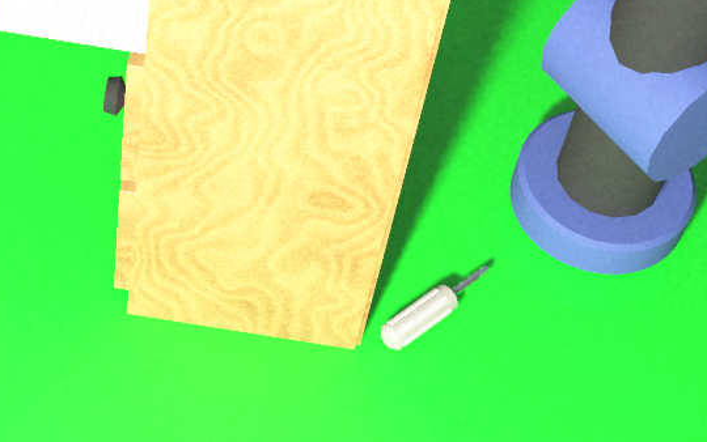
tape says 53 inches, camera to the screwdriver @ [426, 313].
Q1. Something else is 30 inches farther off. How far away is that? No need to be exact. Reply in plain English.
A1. Going by the figure you gave, it's 83 inches.

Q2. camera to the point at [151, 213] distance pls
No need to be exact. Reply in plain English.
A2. 49 inches from the camera.

